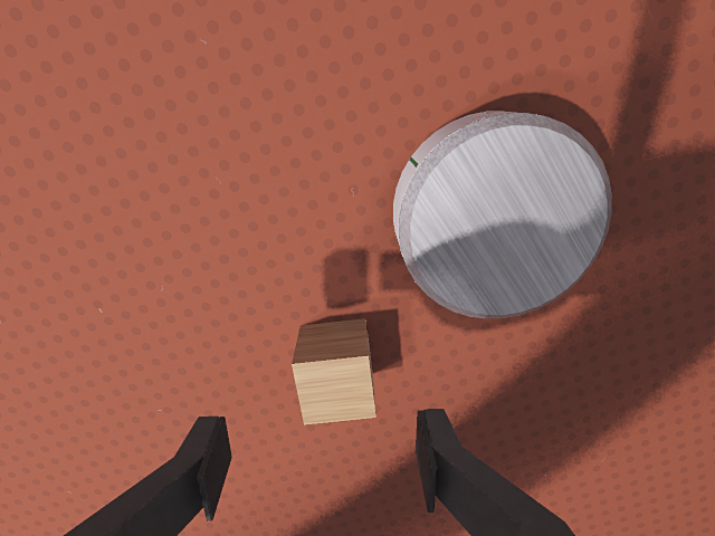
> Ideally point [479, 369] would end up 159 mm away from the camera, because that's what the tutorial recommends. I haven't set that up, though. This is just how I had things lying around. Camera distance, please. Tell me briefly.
Roughly 234 mm from the viewpoint.
